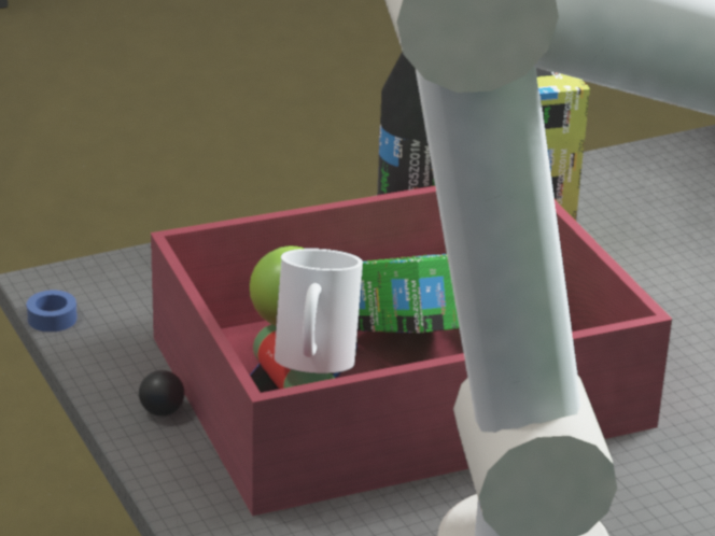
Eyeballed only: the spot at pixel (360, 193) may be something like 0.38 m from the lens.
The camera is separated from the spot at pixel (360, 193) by 3.8 m.
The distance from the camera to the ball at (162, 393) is 1.77 m.
